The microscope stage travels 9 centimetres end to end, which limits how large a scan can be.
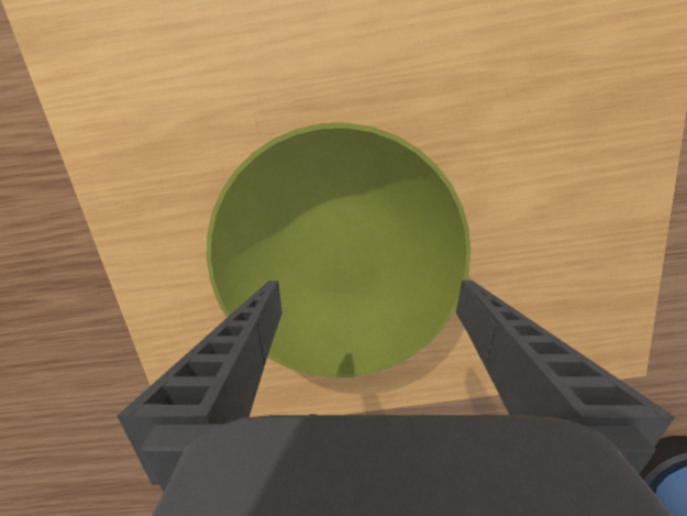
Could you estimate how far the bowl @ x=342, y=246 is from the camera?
22.9 centimetres or so.
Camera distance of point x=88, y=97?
I'd estimate 20.4 centimetres.
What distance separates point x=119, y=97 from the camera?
Somewhere near 20.4 centimetres.
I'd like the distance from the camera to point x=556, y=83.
About 20.3 centimetres.
